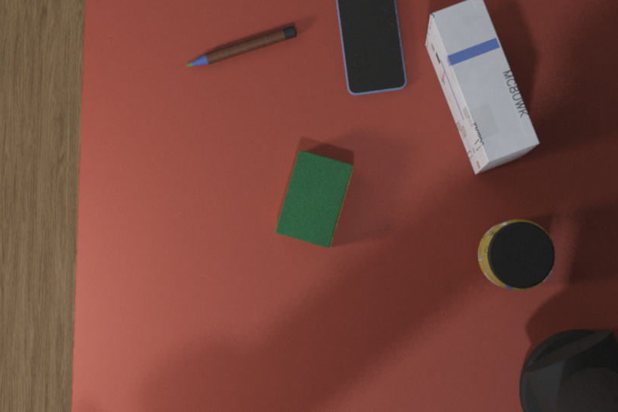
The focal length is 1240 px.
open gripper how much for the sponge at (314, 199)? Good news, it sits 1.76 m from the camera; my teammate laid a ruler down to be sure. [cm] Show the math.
Distance ~ 176.0 cm (as stated)
Endpoints: (286, 191), (341, 206)
Size in the image = sqrt((341 - 286)**2 + (206 - 191)**2) = 57 px
Physical size = distance * size in the image / focal length = 176.0 * 57 / 1240 = 8.1 cm
